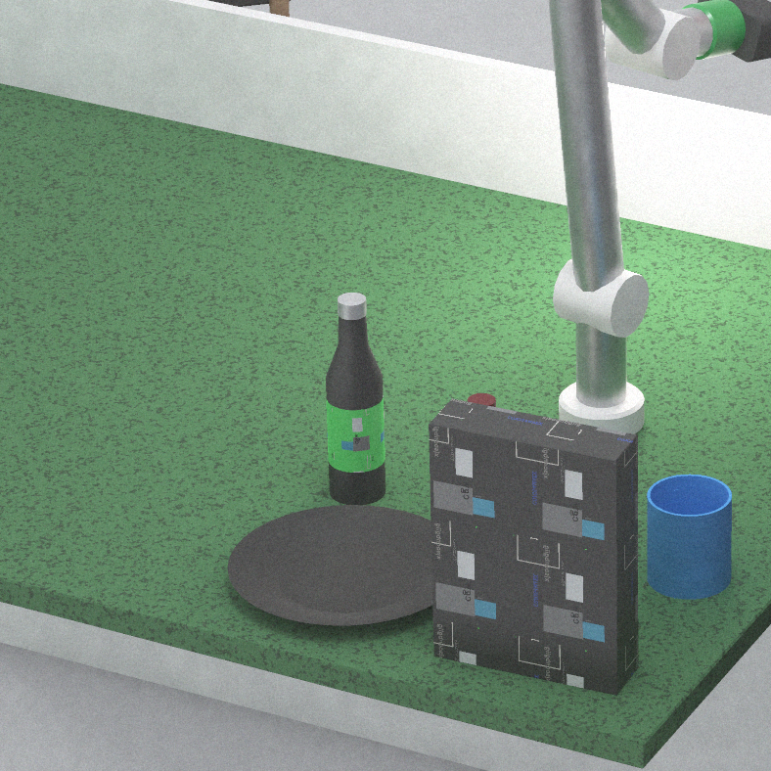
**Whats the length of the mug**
13 cm

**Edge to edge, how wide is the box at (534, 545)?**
21 cm

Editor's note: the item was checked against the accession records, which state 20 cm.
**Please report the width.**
20 cm

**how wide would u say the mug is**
8 cm

